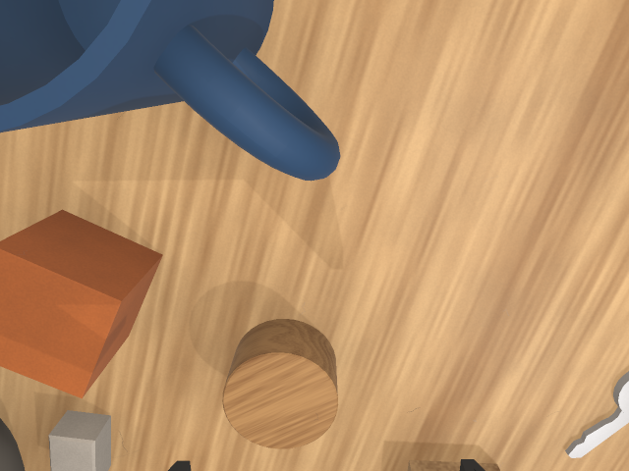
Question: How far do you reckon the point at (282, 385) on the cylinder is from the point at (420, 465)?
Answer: ~8.5 centimeters

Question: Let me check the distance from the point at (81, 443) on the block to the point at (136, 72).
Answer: ~17.4 centimeters

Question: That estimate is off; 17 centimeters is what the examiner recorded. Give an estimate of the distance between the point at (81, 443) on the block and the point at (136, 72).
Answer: 17 centimeters

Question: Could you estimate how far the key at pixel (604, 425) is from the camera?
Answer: ~19.4 centimeters

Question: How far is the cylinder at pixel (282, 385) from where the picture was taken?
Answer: ~16.4 centimeters

